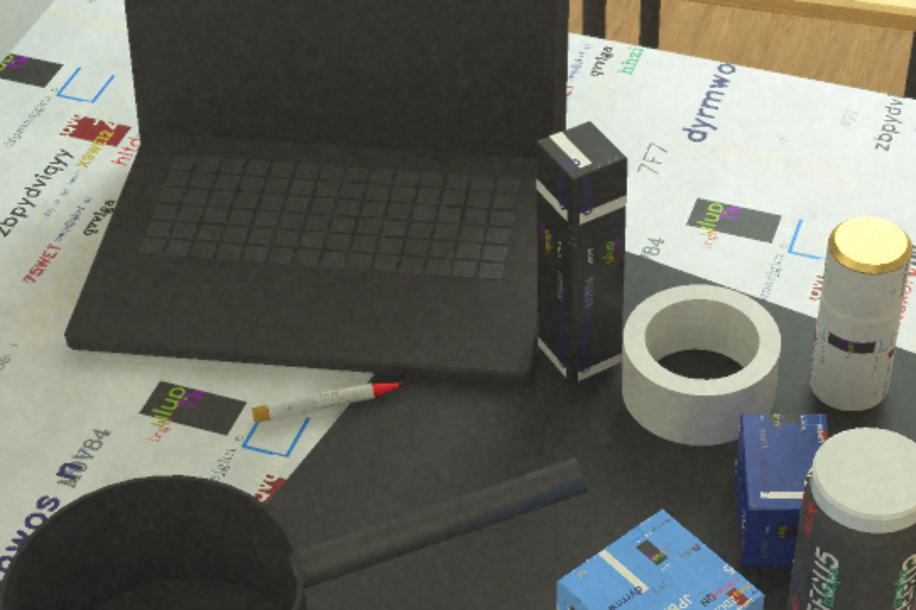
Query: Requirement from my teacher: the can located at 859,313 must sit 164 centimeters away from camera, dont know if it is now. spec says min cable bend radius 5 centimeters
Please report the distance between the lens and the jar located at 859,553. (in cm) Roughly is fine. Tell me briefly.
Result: Somewhere near 106 centimeters.
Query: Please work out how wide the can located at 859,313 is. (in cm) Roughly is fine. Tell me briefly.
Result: My estimate is 5 centimeters.
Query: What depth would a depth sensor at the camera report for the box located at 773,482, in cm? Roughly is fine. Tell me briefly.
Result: It's about 119 centimeters away.
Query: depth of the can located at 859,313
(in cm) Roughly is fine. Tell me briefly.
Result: That's 123 centimeters.
